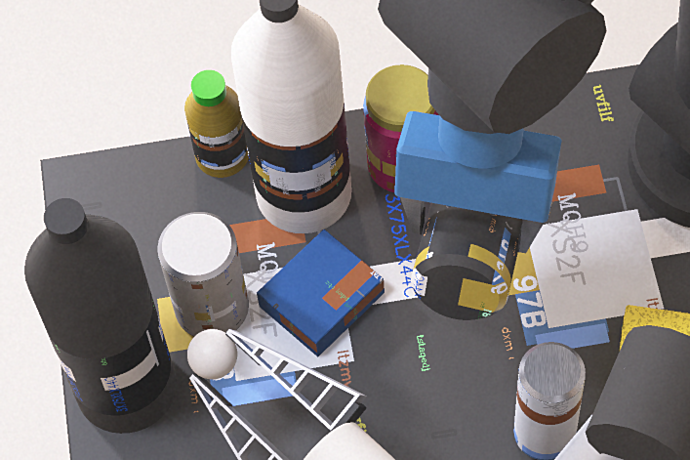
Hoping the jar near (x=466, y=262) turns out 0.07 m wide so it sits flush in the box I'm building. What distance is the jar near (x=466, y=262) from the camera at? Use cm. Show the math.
Real size ≈ 7.4 cm
Endpoints: (418, 253), (512, 274)
Apparent size = √((512 - 418)² + (274 - 253)²) = 96 px
Focal length ≈ 1930 px
Depth = focal length · real size / apparent size = 1930 · 7.4 / 96 = 148.8 cm
